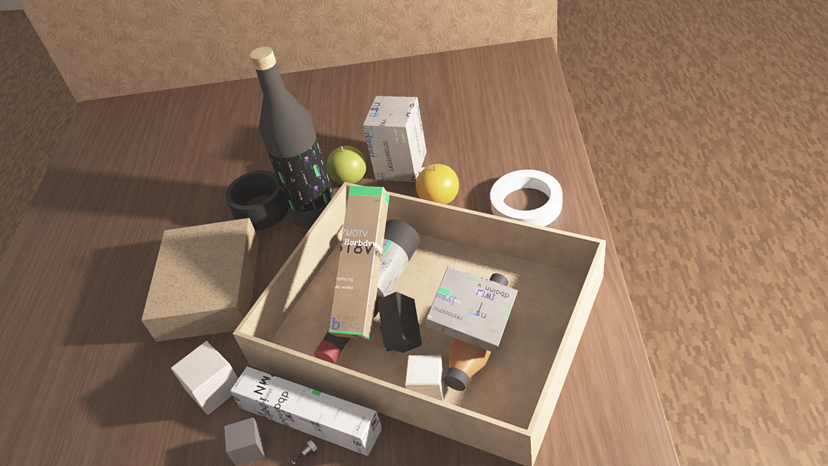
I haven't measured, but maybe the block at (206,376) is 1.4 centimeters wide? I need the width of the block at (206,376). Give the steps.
Depth ≈ 90.3 cm
Endpoints: (188, 392), (227, 361)
Size in pixels = √((227 − 188)² + (392 − 361)²) = 50 px
Focal length ≈ 720 px
True size = depth × size in pixels ÷ focal length = 90.3 × 50 ÷ 720 = 6.3 cm
